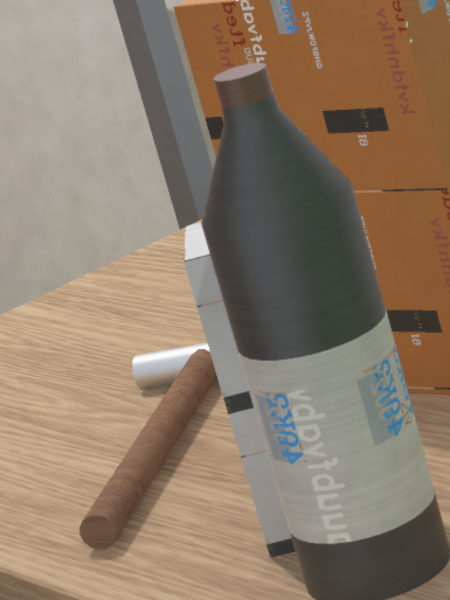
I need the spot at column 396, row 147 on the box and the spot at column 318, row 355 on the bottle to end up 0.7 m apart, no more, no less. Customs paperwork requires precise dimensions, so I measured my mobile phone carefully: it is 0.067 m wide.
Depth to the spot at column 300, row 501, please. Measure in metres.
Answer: 1.4 m
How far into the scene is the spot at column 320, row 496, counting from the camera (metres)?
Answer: 1.4 m
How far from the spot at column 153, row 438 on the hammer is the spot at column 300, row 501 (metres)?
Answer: 0.3 m
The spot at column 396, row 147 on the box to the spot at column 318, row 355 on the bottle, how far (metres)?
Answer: 0.3 m
